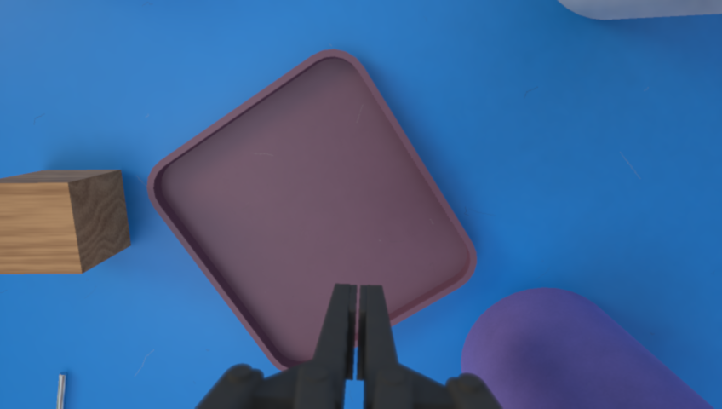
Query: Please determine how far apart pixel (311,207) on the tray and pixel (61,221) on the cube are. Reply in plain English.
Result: I get 0.101 m.
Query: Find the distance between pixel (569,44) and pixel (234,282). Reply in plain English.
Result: Approximately 0.188 m.
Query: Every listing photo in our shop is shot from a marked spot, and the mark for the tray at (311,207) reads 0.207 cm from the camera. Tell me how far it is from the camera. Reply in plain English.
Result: That 0.207 cm doesn't fit this picture. I'd estimate 0.207 m.
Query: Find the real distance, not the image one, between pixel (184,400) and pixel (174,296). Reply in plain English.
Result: It's about 0.059 m.
